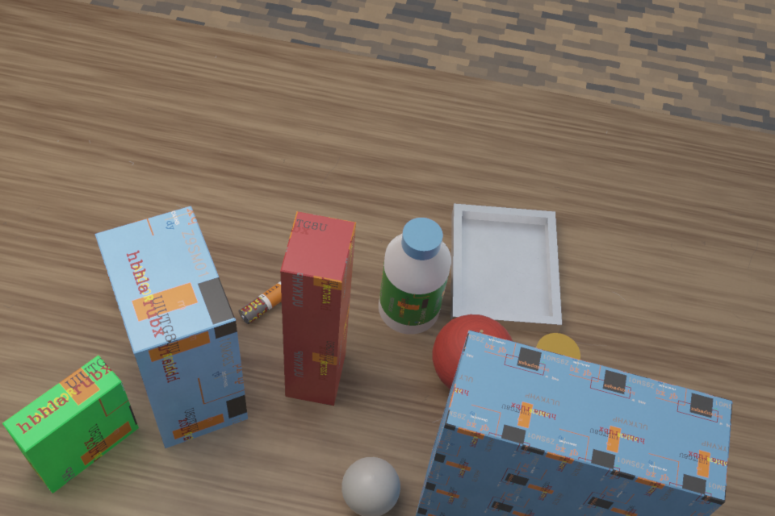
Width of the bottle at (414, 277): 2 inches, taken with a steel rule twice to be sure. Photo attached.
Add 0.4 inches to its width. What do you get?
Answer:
2.4 inches
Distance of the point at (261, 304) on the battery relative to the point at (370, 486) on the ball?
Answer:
7.5 inches
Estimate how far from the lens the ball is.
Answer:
27.4 inches
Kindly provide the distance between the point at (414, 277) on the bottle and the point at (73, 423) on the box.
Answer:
10.6 inches
